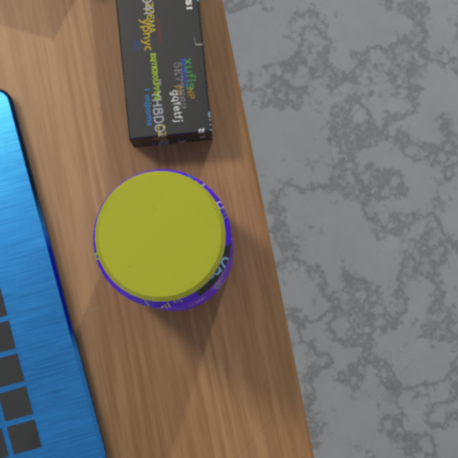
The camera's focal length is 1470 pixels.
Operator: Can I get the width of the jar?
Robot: 68 mm wide.
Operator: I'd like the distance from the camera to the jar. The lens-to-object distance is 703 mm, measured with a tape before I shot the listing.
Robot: That's 703 mm.
